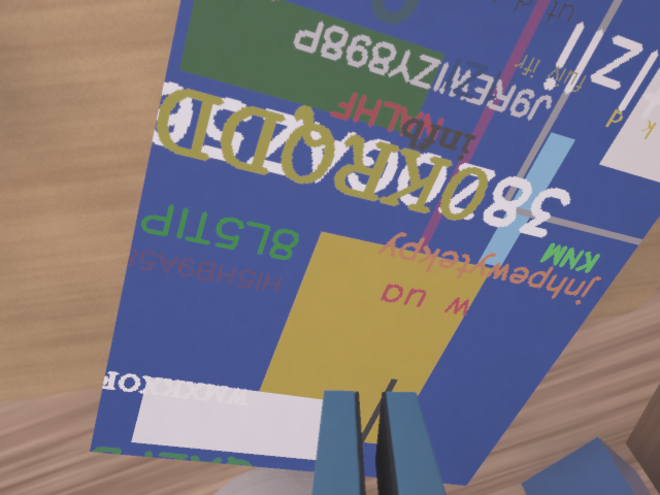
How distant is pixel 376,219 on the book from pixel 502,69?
About 4.2 cm, straight-line.
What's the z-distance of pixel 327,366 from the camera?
That's 16.5 cm.
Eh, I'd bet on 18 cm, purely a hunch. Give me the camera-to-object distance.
16.5 cm or so.
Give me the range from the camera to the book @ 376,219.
Its depth is about 14 cm.
